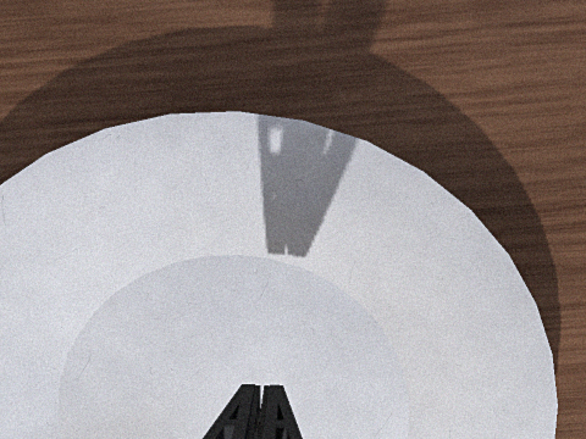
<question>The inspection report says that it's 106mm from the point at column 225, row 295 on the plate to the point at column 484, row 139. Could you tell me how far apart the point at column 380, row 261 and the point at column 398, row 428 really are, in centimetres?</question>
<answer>~7.1 cm</answer>
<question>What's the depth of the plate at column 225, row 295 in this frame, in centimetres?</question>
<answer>~18.1 cm</answer>
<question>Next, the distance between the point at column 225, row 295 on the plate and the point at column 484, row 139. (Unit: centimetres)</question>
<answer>10.6 cm</answer>
